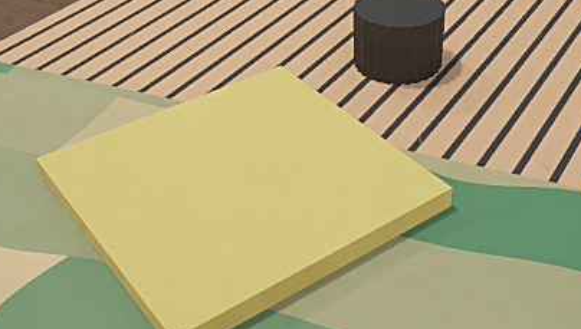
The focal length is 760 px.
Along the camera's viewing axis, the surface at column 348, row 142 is 277 millimetres out.
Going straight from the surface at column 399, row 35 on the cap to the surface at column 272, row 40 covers 73 millimetres.
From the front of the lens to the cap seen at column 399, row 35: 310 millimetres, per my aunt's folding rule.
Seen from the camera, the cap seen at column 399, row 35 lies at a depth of 310 millimetres.
